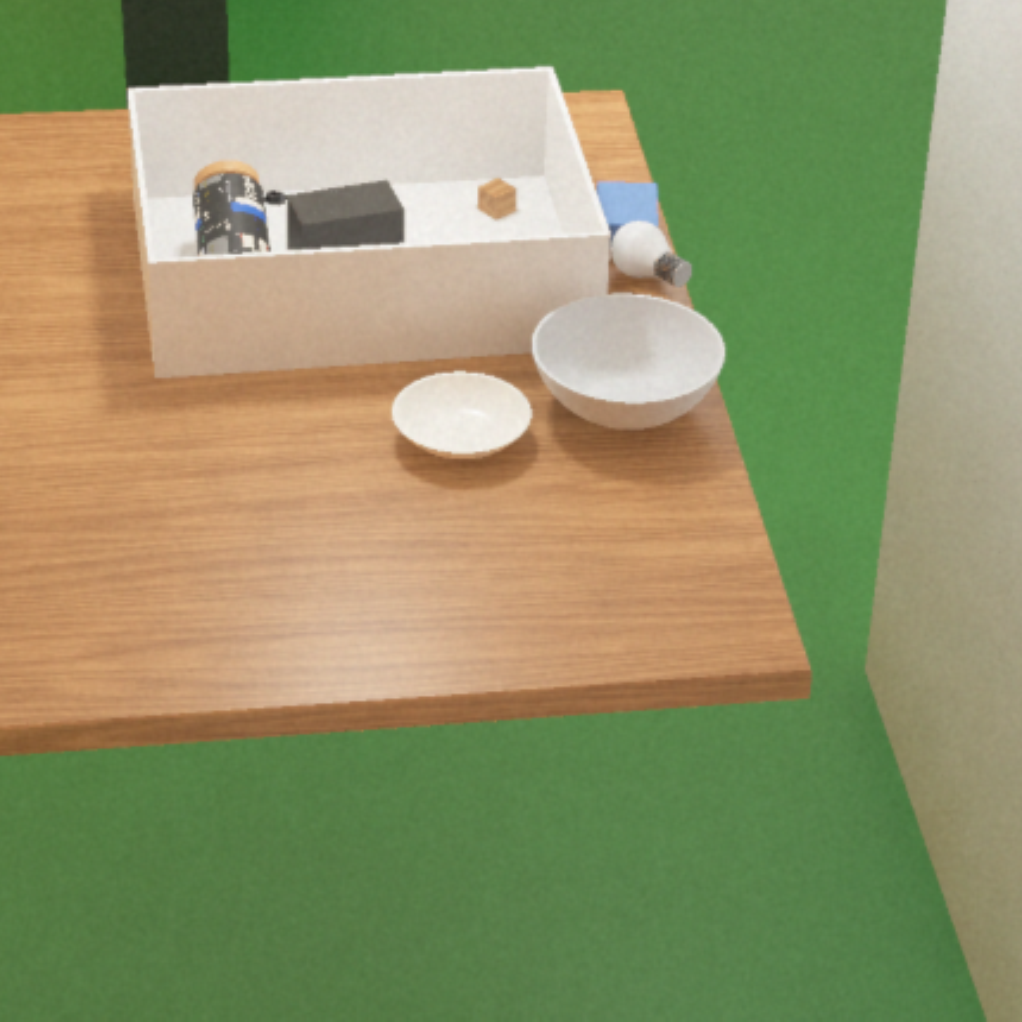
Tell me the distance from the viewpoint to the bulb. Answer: 2.82 m
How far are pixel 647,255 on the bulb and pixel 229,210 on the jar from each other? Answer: 0.38 m
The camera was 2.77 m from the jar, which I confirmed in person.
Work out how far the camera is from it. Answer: 2.77 m
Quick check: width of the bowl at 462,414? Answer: 0.12 m
